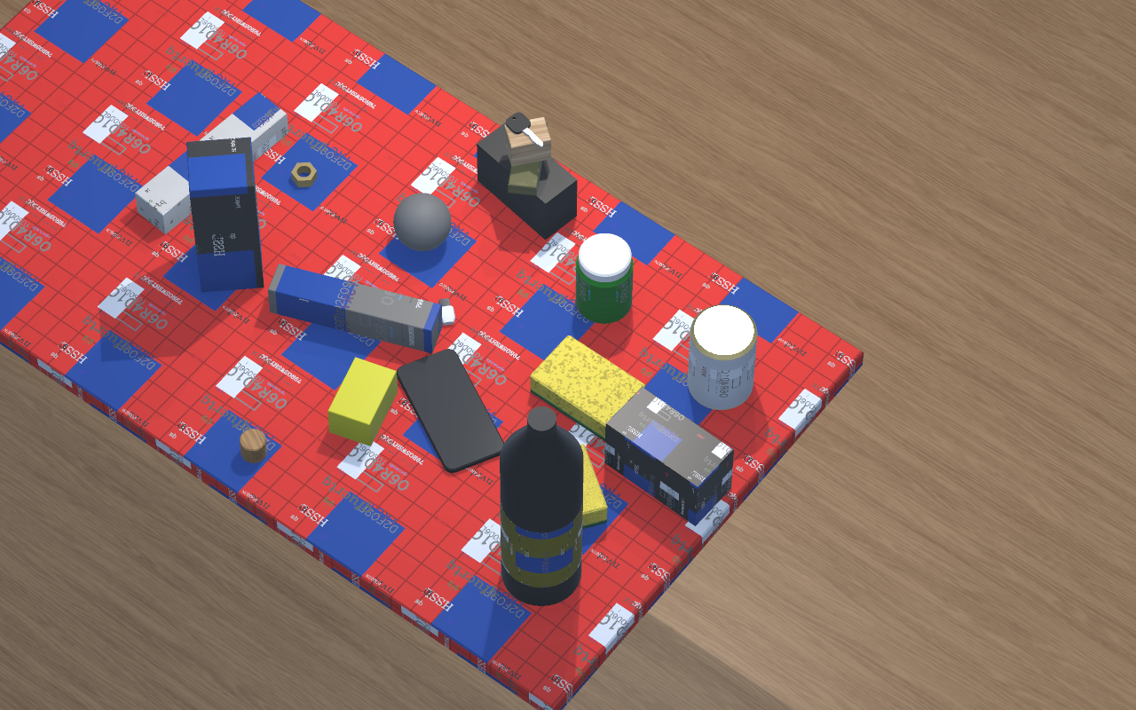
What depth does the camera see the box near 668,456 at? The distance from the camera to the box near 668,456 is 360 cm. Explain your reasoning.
Distance = 360.0 cm (from the question)
No estimate is needed, so the answer is 360.0 cm.
